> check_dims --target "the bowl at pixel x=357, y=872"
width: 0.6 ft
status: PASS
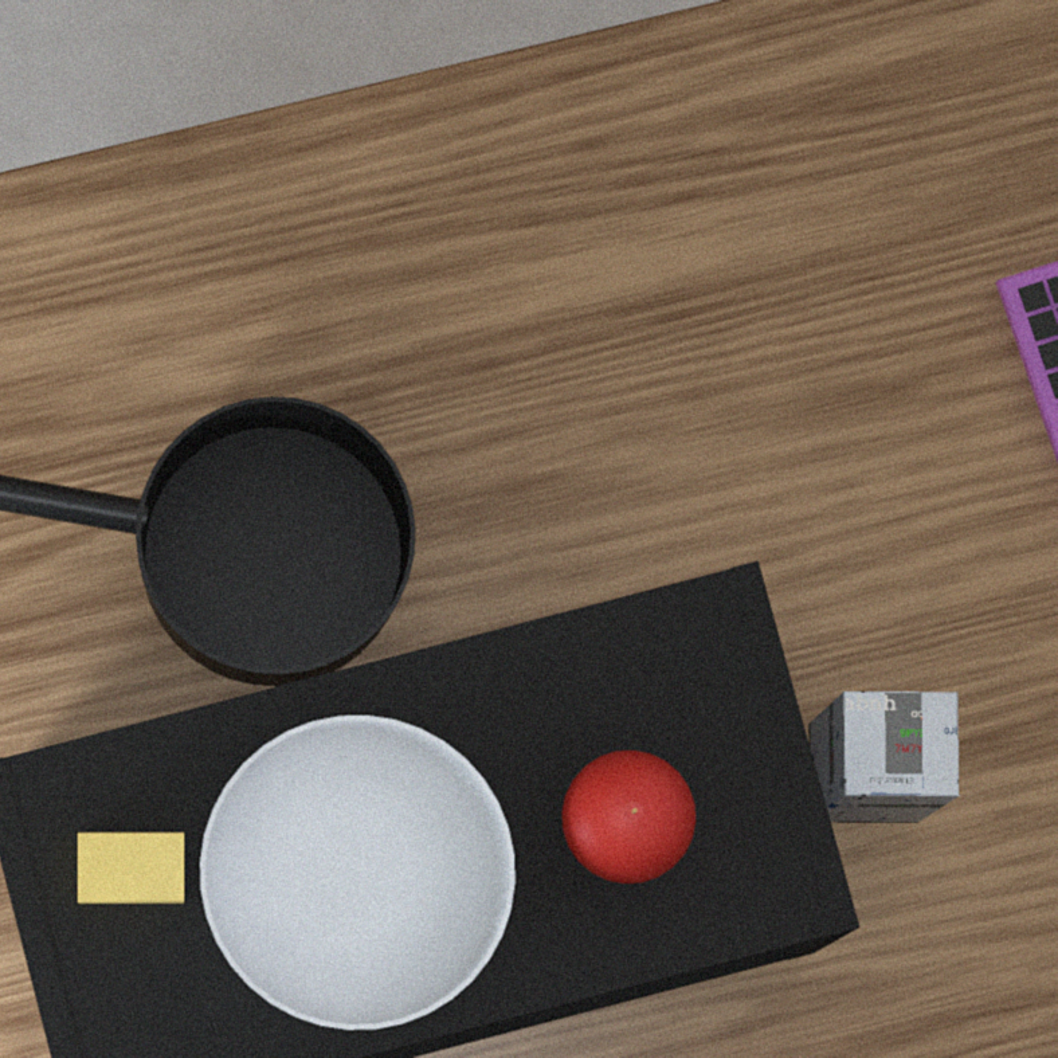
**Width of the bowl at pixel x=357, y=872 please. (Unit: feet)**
0.6 ft

